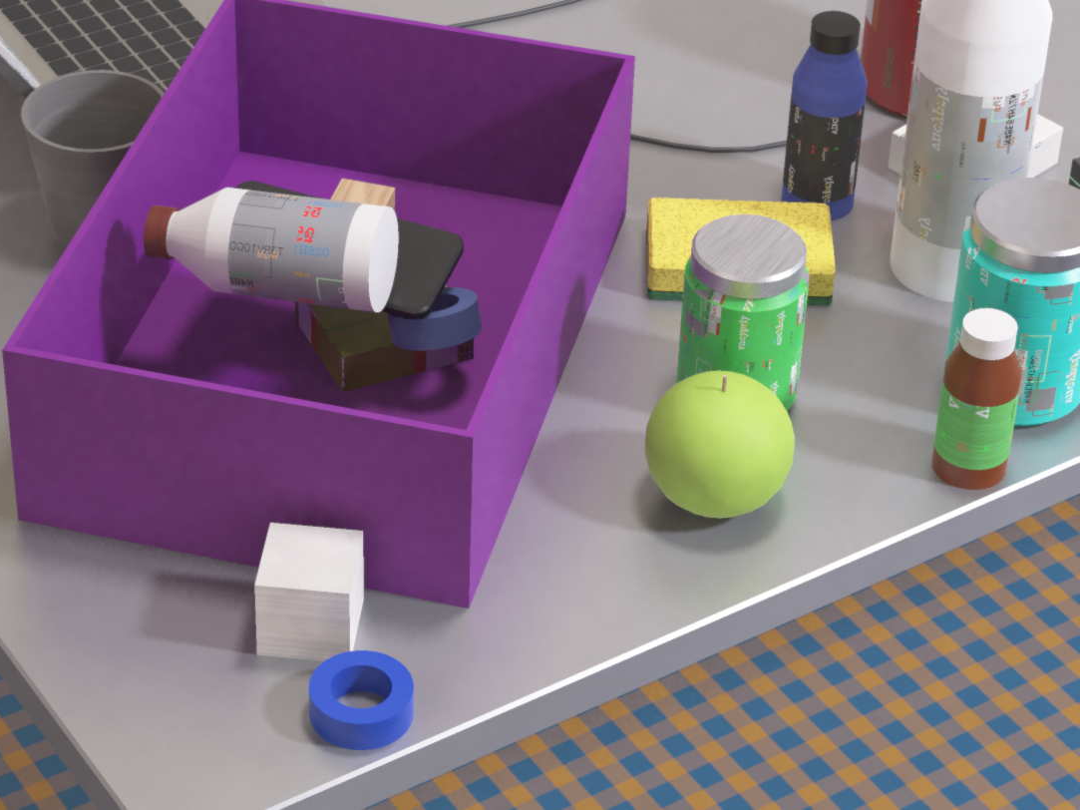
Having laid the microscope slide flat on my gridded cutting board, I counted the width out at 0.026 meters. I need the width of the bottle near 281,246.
0.06 meters.

